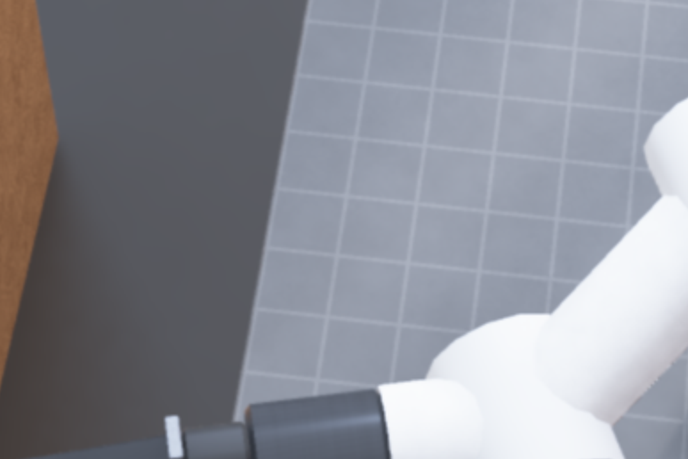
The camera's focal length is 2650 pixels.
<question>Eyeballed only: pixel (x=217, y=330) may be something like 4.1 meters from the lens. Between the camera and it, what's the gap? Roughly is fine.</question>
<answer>around 2.6 meters</answer>
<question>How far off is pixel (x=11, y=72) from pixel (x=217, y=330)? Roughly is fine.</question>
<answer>around 0.3 meters</answer>
